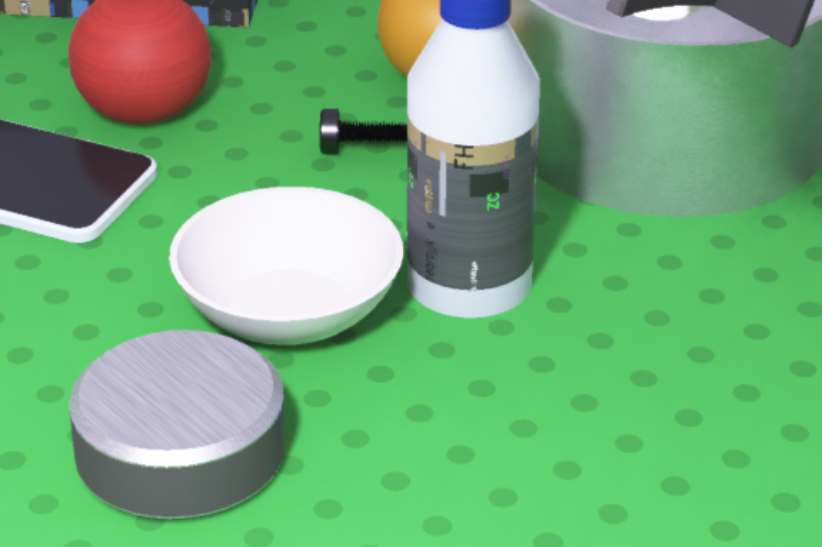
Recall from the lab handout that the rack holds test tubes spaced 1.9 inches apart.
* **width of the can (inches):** 3.3
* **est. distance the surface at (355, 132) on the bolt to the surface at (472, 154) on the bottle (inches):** 6.4
